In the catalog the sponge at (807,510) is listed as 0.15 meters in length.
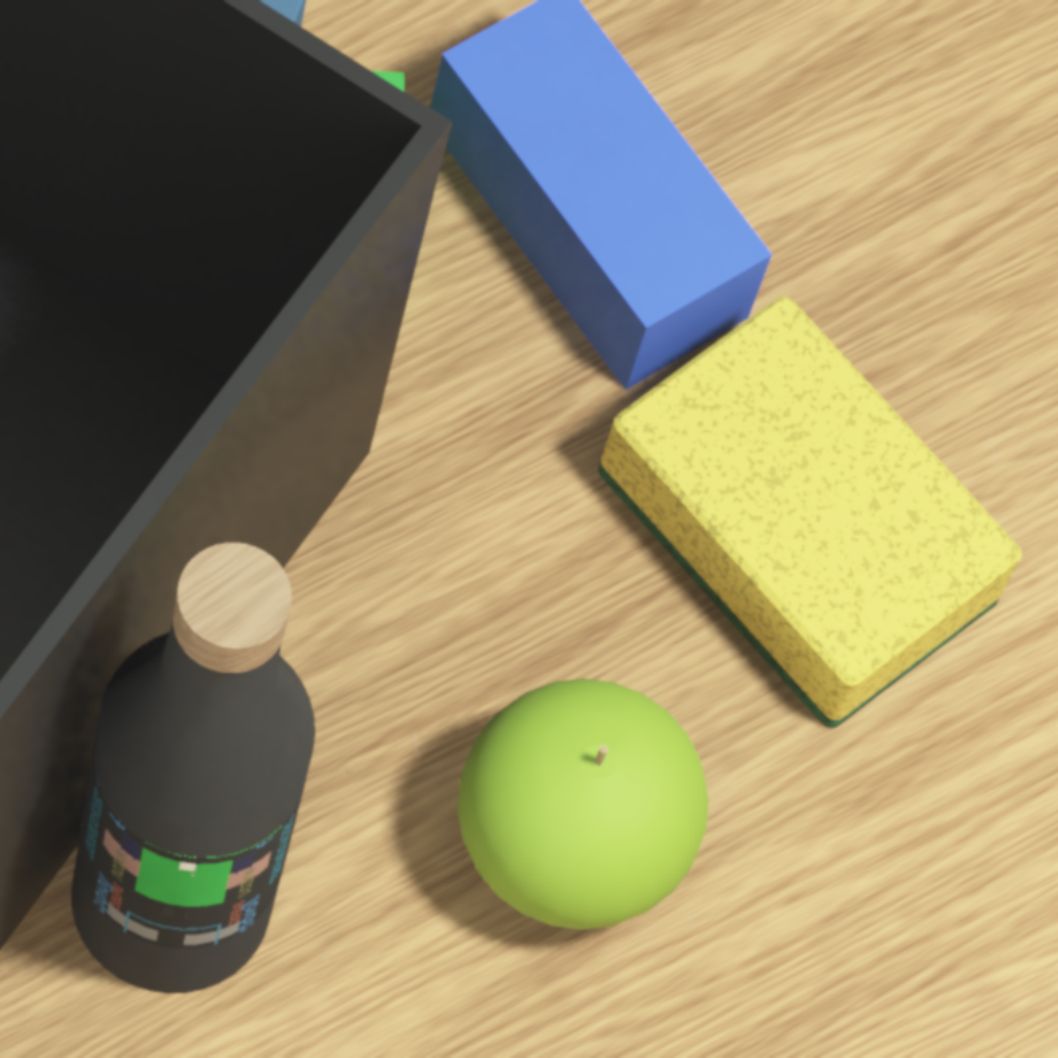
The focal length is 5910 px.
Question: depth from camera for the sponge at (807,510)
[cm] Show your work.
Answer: True size = 15.0 cm (your figure)
Endpoints: (681, 367), (935, 652)
Size in pixels = sqrt((935 - 681)^2 + (652 - 367)^2) = 382 px
Distance from the camera = focal length * true size / size in pixels = 5910 * 15.0 / 382 = 232.1 cm
